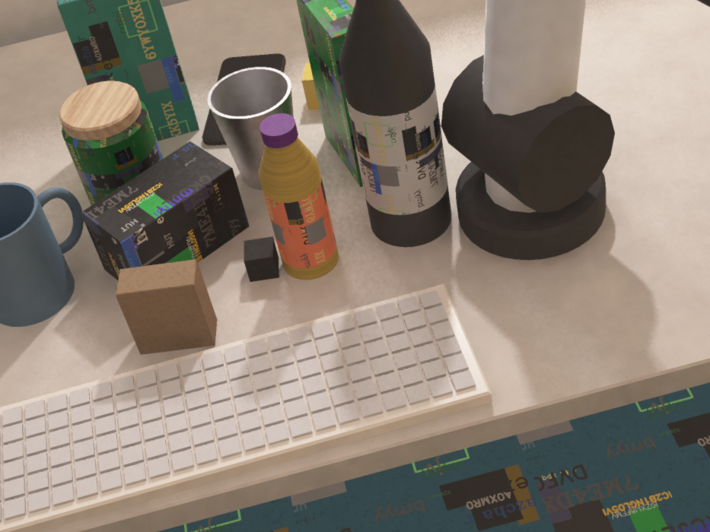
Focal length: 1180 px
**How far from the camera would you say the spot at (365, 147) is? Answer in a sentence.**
Along the camera's viewing axis, the spot at (365, 147) is 100.8 centimetres out.

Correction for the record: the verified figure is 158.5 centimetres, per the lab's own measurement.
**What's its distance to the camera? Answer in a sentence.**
The scene depth at the spot at (365, 147) is 158.5 centimetres.

